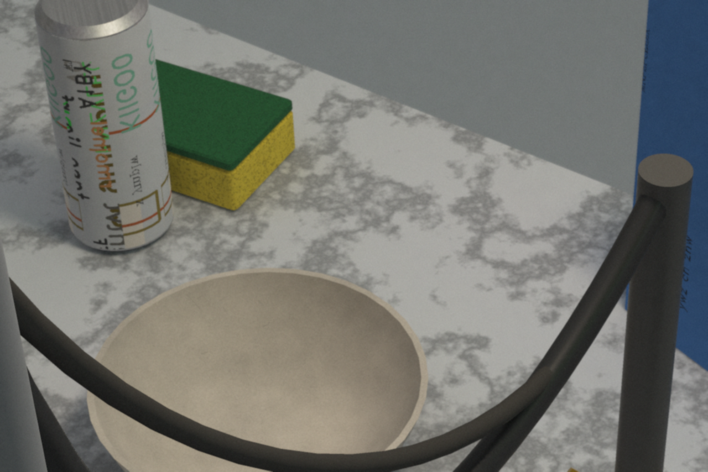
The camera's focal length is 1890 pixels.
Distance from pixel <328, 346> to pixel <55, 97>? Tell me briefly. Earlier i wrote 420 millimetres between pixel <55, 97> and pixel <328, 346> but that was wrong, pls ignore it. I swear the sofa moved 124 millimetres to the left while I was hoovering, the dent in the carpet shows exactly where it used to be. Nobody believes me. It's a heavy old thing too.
roughly 177 millimetres

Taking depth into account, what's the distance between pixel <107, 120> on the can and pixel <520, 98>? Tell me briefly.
Straight line: 1276 millimetres.

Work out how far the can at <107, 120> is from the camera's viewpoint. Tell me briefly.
The can at <107, 120> sits about 889 millimetres away.

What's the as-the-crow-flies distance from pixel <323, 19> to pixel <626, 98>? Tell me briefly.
My estimate is 386 millimetres.

